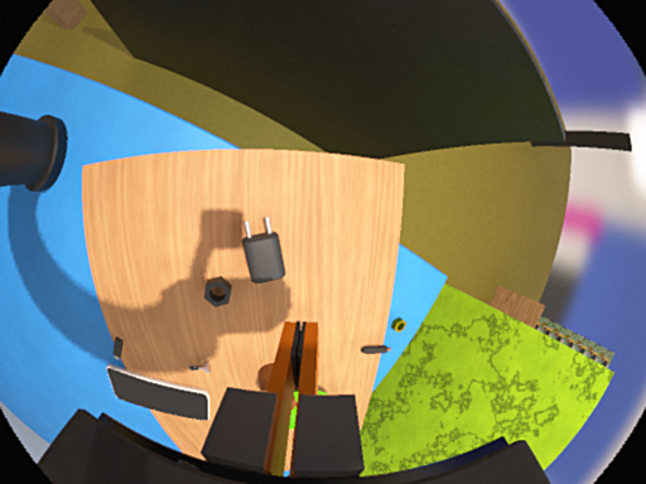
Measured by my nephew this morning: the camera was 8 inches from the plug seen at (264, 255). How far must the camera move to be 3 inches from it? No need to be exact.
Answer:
That comes to 5 inches.
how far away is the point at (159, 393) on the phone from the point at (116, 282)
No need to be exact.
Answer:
It comes to 7 inches.
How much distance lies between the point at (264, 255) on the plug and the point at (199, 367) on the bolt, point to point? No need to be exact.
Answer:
7 inches
